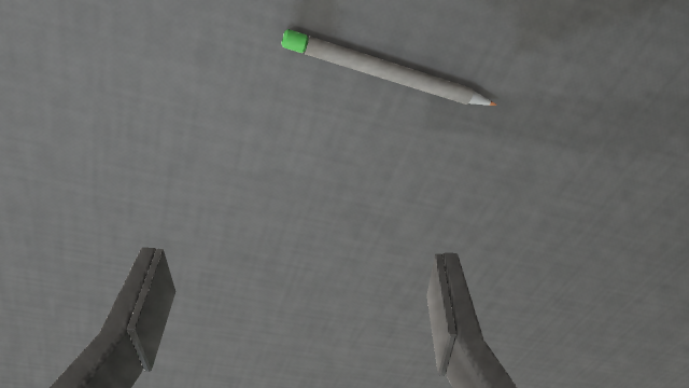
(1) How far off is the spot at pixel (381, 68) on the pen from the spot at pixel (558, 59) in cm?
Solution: 7.2cm.
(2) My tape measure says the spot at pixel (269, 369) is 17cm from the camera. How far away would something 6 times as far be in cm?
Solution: 102cm.
